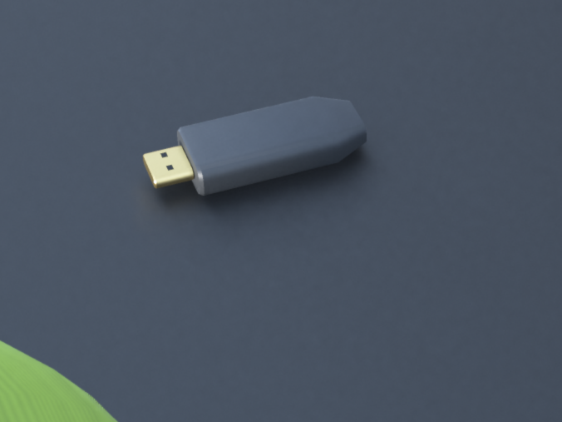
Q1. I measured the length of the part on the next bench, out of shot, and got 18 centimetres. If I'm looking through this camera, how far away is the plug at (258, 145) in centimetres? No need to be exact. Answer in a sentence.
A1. It's roughly 29 centimetres from the lens.

